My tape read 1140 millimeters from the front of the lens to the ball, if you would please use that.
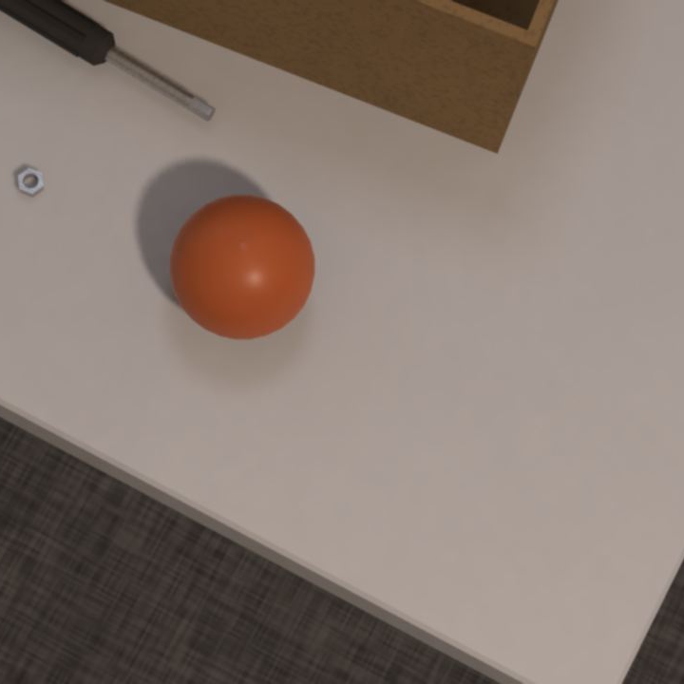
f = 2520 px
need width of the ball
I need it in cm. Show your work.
Depth ≈ 114.0 cm (given)
Opposite edges: (170, 266), (313, 266)
Span in the image = 313 - 170 = 143 px
True span = depth · span in the image / focal length = 114.0 · 143 / 2520 = 6.5 cm
